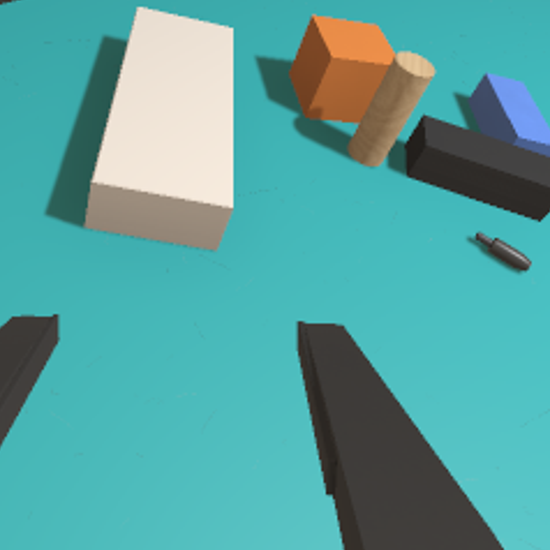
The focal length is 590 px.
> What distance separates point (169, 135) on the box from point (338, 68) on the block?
5.8 inches.
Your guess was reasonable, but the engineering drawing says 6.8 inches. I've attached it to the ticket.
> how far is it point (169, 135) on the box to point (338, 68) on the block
6.8 inches.
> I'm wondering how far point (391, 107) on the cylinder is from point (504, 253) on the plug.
5.3 inches.
